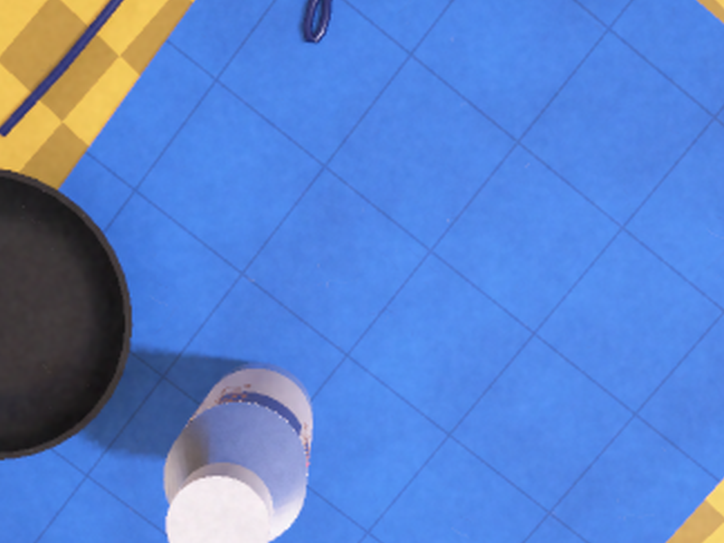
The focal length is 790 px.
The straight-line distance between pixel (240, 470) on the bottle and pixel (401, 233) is 15.3 cm.
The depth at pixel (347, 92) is 34.6 cm.
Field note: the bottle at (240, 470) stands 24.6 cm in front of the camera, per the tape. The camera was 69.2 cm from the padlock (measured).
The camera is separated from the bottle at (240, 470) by 24.6 cm.
